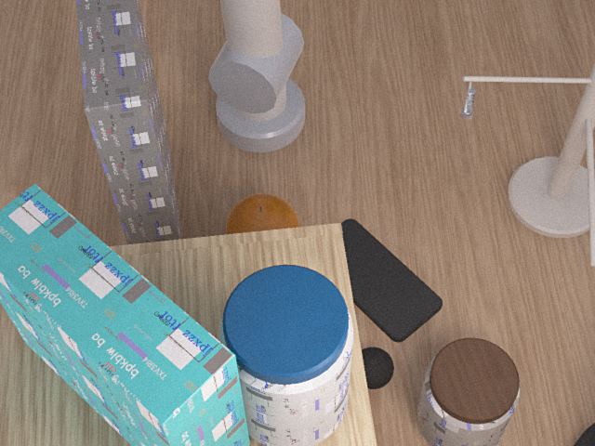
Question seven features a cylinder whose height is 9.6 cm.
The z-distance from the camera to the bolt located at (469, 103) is 88.3 cm.
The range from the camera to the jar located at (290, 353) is 58.2 cm.
